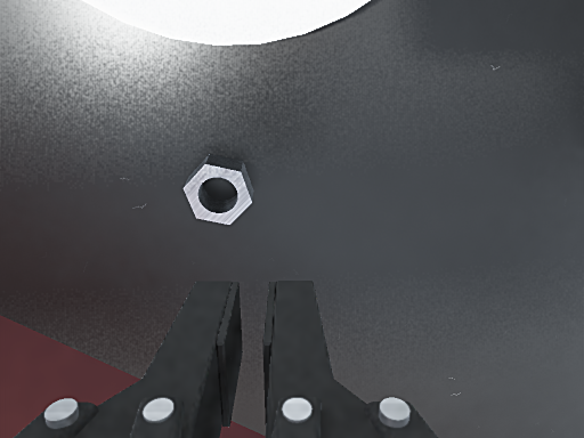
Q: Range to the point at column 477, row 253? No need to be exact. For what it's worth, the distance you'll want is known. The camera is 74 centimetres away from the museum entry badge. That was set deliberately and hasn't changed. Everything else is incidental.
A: I'd say 21 centimetres.
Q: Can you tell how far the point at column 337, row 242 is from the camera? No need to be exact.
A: Approximately 21 centimetres.
